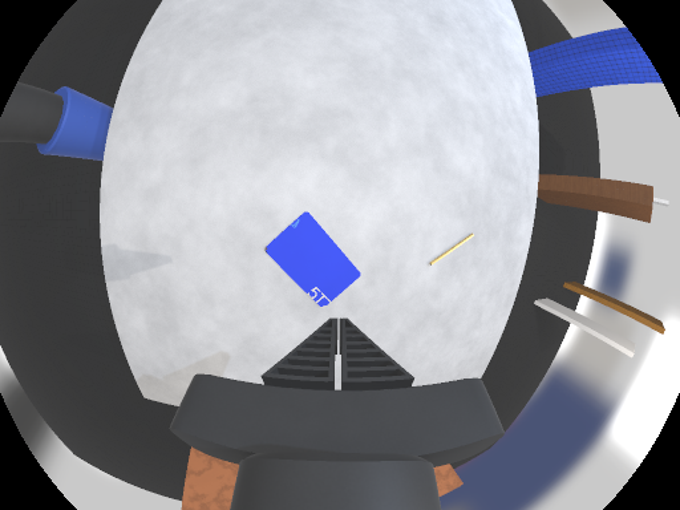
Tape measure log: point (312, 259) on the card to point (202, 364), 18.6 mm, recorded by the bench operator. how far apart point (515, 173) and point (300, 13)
35.8 cm
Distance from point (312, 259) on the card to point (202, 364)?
It looks closer to 18.6 cm, so I'd double-check that 18.6 mm.
